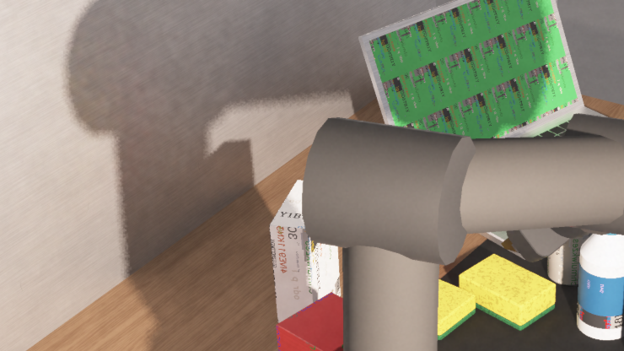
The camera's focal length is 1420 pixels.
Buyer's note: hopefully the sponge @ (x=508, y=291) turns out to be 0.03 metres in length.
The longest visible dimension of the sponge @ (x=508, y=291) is 0.11 metres.
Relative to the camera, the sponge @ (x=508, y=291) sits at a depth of 1.62 metres.
